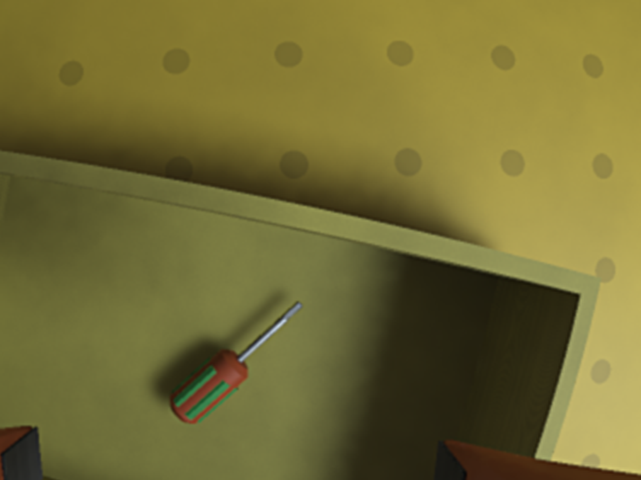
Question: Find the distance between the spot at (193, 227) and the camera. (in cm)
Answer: 26.2 cm

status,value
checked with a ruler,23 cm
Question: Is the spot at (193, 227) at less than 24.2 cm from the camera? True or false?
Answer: True

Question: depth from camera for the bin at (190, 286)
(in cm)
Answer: 23 cm

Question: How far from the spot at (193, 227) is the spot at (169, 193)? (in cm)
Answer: 7.4 cm

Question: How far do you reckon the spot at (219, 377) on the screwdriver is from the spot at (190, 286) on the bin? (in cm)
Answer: 4.1 cm

